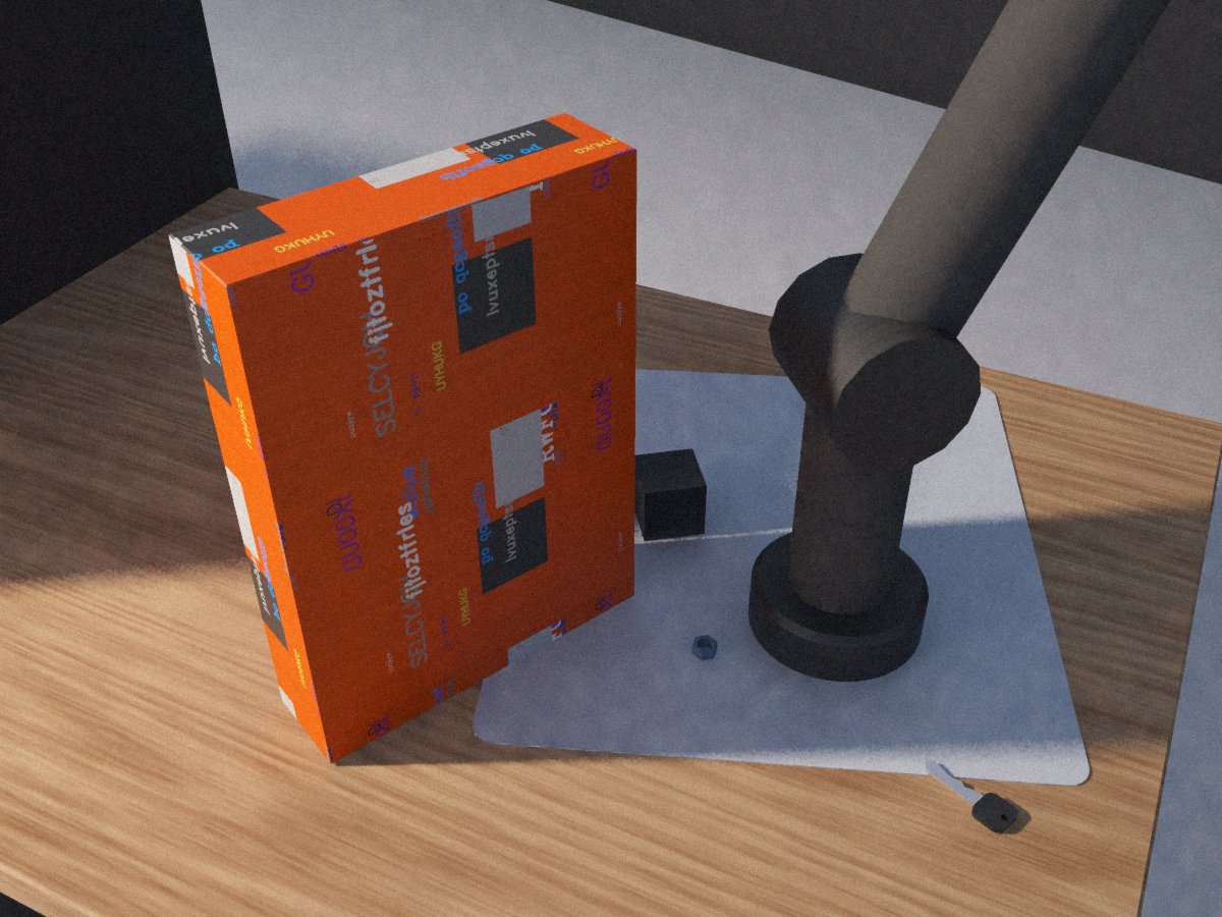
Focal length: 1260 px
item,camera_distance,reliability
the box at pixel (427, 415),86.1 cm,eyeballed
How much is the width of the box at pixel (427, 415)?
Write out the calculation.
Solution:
Distance ≈ 62.1 cm
Endpoints: (231, 491), (634, 392)
Size in the image = sqrt((634 - 231)^2 + (491 - 392)^2) = 415 px
Physical size = distance * size in the image / focal length = 62.1 * 415 / 1260 = 20.5 cm
